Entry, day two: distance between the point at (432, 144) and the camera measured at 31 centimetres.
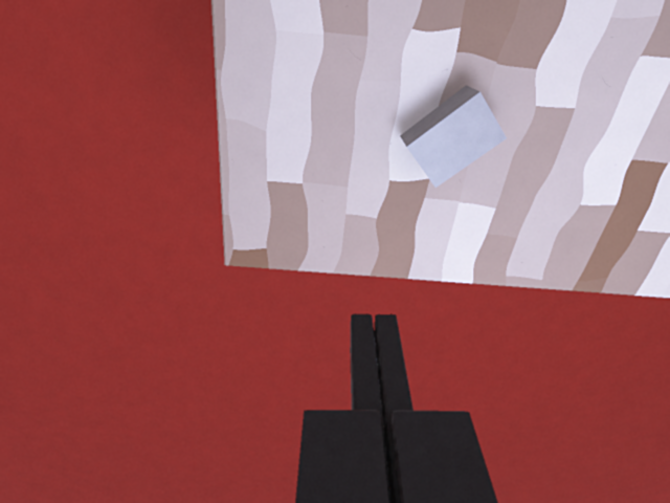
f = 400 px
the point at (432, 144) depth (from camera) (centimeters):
31
